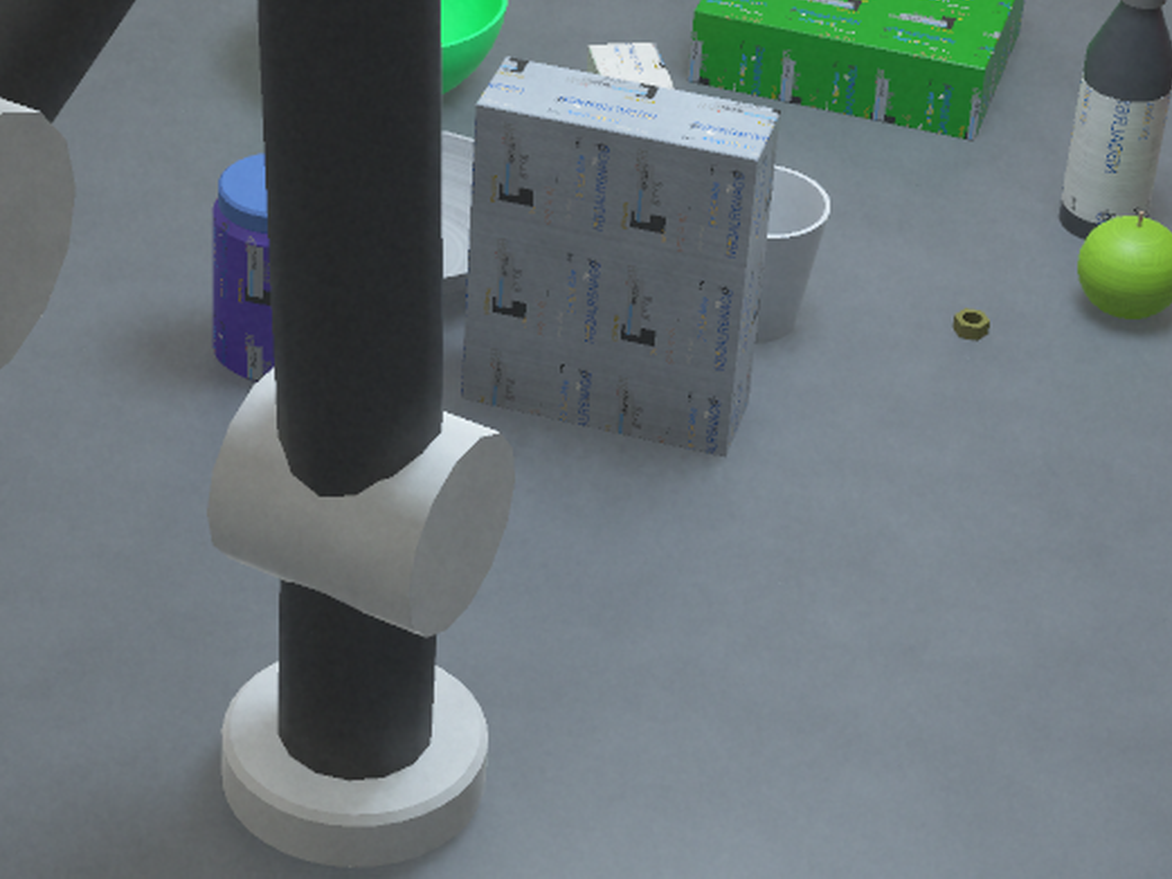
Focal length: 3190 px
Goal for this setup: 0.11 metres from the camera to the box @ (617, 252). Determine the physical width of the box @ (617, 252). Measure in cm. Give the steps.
Depth ≈ 181.6 cm
Edge pixels: (467, 240), (760, 272)
Size in pixels = √((760 − 467)² + (272 − 240)²) = 295 px
True size = depth × size in pixels ÷ focal length = 181.6 × 295 ÷ 3190 = 16.8 cm
